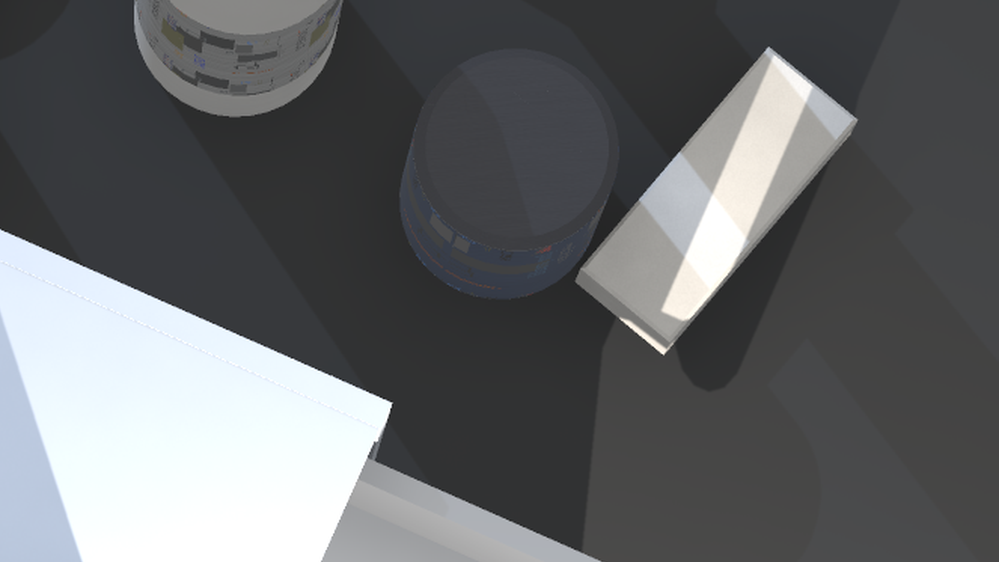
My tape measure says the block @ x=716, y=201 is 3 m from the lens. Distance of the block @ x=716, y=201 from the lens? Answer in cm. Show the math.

Distance ≈ 300.0 cm (from the question)
So the depth is 300.0 cm.
